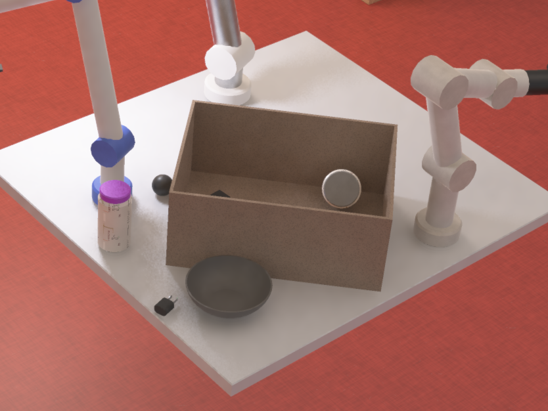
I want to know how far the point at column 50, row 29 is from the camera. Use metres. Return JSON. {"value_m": 4.81}
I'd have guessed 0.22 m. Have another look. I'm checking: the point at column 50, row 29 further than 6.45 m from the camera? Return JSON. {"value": false}
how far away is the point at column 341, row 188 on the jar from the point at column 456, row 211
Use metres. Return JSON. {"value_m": 0.29}
